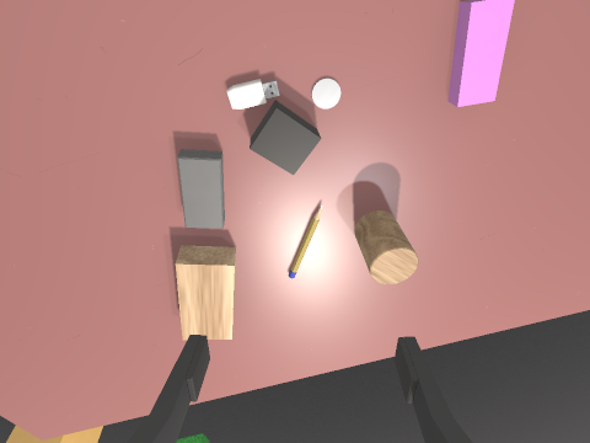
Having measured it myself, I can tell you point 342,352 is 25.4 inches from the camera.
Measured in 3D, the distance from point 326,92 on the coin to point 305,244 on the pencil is 8.1 inches.
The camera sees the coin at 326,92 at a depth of 14.2 inches.
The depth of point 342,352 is 25.4 inches.
